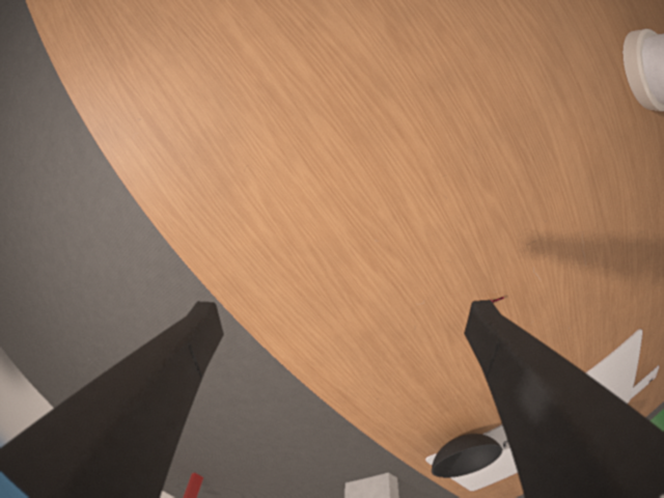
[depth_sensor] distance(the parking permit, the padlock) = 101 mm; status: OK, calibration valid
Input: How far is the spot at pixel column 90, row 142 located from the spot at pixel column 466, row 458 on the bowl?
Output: Going straight from the spot at pixel column 466, row 458 on the bowl to the spot at pixel column 90, row 142 covers 1622 mm.
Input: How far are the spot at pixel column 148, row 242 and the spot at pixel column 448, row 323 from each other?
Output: The spot at pixel column 148, row 242 and the spot at pixel column 448, row 323 are 1246 mm apart.
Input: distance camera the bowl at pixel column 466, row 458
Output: In camera coordinates, the bowl at pixel column 466, row 458 has a depth of 368 mm.
